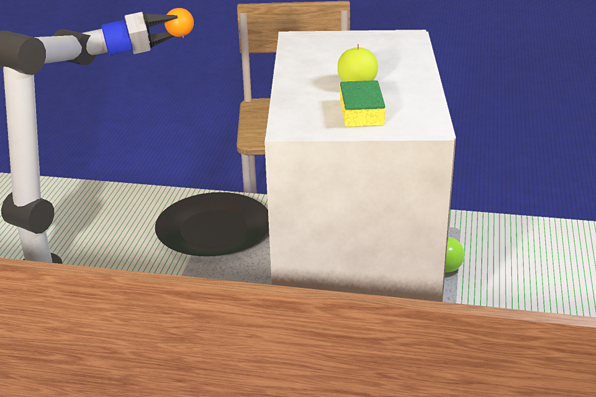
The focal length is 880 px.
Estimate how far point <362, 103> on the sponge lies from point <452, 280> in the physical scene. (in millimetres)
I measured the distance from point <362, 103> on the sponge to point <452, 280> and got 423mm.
423
